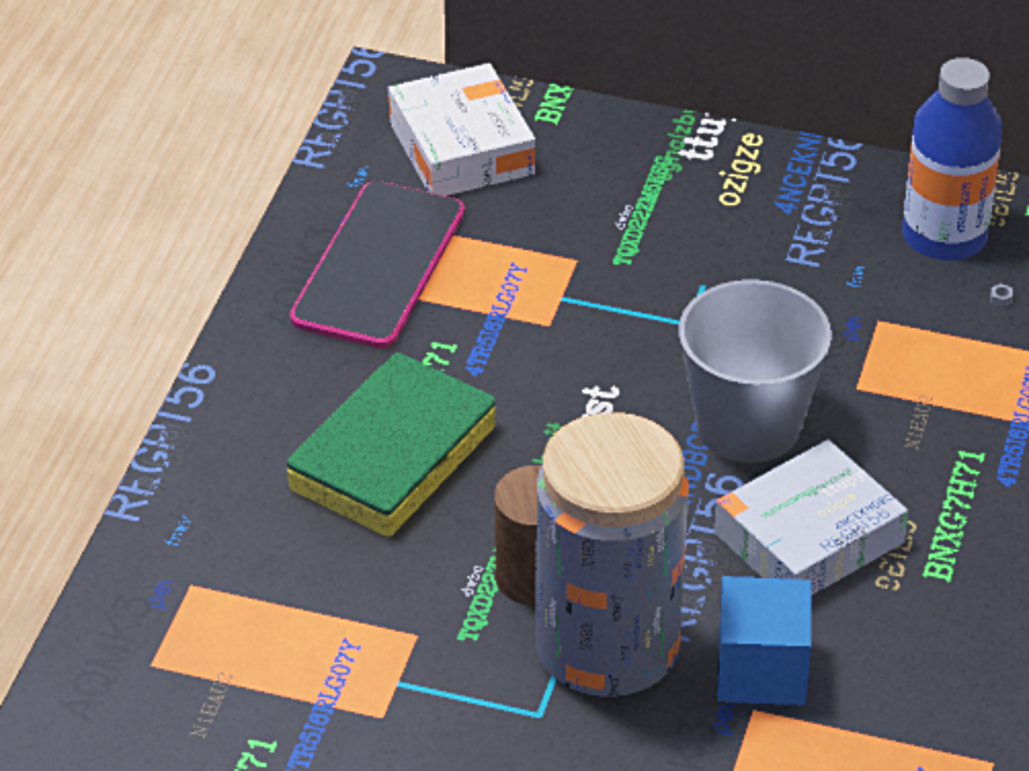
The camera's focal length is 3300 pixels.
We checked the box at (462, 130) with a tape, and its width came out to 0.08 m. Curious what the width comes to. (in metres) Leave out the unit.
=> 0.08
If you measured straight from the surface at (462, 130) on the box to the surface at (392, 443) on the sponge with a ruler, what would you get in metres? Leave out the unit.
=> 0.29
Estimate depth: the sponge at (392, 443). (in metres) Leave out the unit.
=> 1.98
